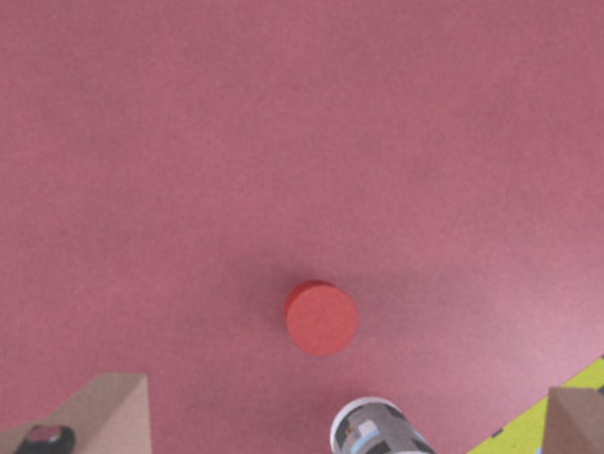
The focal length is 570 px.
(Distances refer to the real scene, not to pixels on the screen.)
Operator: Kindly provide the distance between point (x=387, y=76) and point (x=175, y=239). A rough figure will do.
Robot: A string stretched from point (x=387, y=76) to point (x=175, y=239) would measure 8in.
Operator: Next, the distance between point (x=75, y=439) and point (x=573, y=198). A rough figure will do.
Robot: A string stretched from point (x=75, y=439) to point (x=573, y=198) would measure 17in.
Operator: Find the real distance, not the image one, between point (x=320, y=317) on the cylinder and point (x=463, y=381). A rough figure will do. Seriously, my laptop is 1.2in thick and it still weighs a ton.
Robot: The segment joining point (x=320, y=317) on the cylinder and point (x=463, y=381) has a length of 5in.
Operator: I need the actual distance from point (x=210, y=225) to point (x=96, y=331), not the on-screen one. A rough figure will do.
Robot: Point (x=210, y=225) and point (x=96, y=331) are 4in apart.
